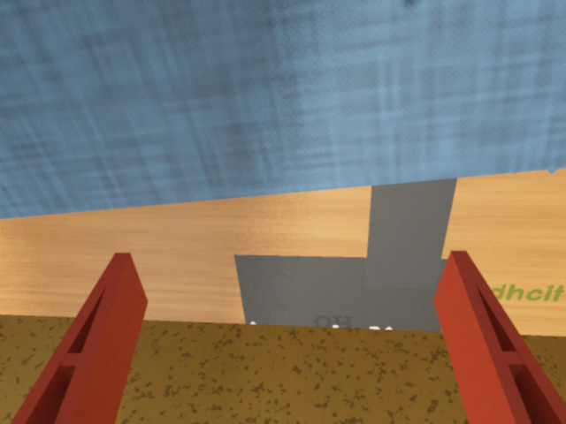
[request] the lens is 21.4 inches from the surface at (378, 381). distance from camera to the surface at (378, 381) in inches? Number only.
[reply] 21.4
